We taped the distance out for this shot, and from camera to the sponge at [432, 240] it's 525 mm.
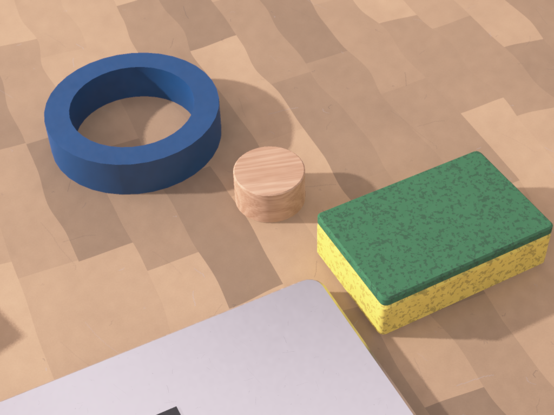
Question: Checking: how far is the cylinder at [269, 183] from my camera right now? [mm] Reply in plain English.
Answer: The cylinder at [269, 183] has a depth from the camera of 568 mm.

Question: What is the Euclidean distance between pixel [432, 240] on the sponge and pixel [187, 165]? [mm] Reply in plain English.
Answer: The direct distance between pixel [432, 240] on the sponge and pixel [187, 165] works out to 158 mm.

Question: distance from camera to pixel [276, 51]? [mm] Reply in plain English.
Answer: The range from the camera to pixel [276, 51] is 692 mm.

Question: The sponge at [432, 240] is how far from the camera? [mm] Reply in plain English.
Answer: The sponge at [432, 240] has a depth from the camera of 525 mm.

